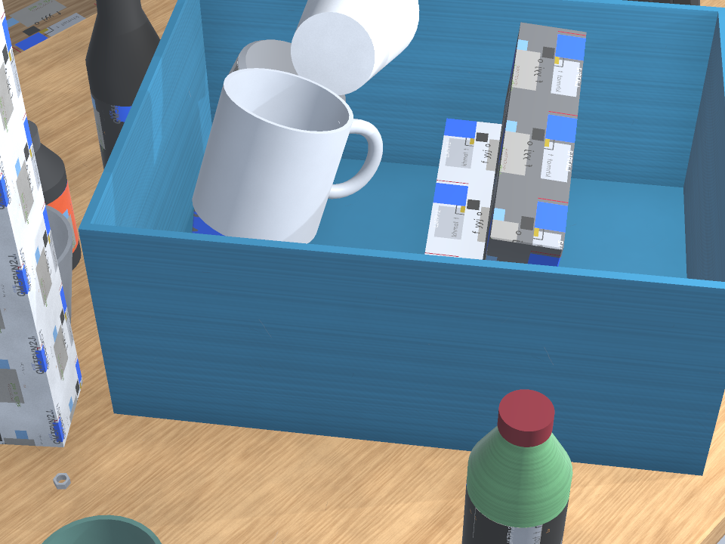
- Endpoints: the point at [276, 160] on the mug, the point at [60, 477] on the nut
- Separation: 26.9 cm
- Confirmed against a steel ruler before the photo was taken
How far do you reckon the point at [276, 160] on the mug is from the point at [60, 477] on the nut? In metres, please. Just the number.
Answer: 0.269
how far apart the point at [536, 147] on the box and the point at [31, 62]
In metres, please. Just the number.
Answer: 0.6
